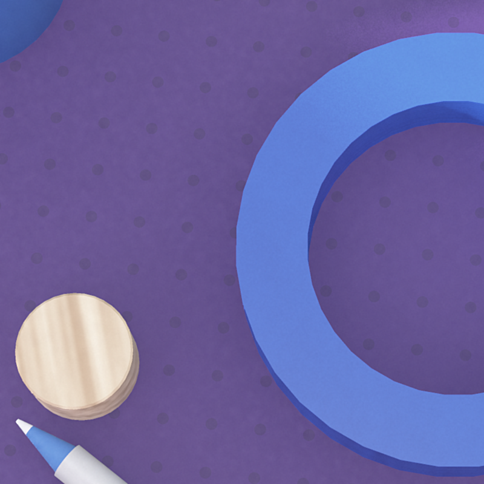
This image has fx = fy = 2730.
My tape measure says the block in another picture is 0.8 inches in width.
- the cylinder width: 1.2 inches
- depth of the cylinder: 27 inches
